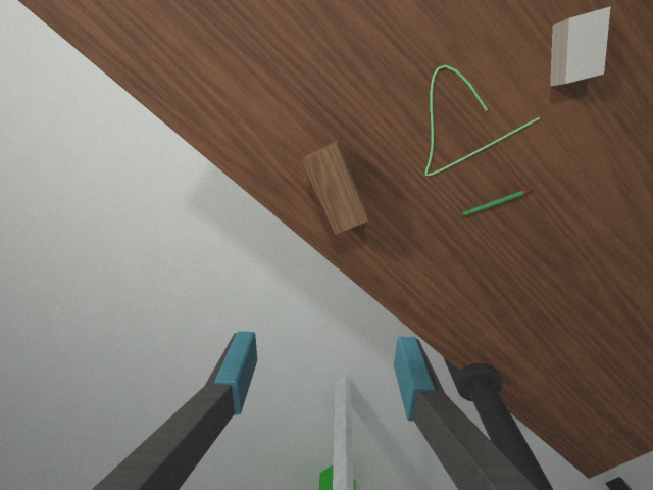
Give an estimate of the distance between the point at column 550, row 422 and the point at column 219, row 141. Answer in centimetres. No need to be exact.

89

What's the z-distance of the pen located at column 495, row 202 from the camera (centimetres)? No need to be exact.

47

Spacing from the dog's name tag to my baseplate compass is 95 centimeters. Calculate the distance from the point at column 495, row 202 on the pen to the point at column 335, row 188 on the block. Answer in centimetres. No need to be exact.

26

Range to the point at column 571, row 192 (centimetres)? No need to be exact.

46

